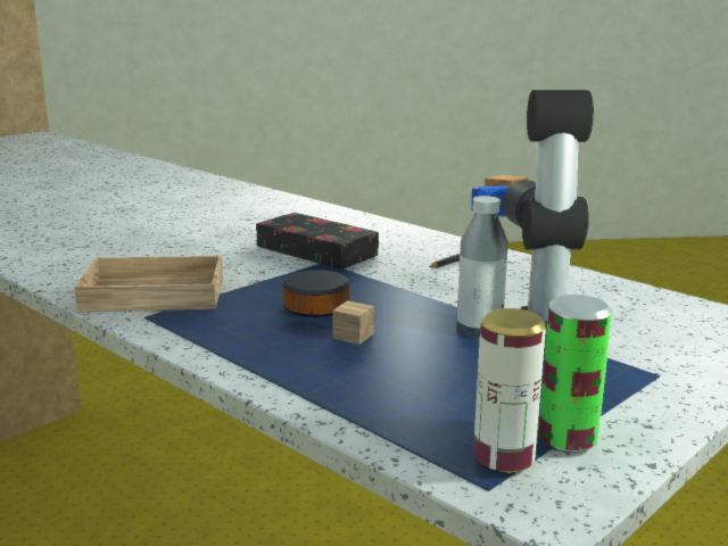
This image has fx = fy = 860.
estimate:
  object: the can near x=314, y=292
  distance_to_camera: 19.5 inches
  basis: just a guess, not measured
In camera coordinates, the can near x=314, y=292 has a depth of 41.1 inches.
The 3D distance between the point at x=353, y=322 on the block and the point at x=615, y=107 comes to 133.4 inches.
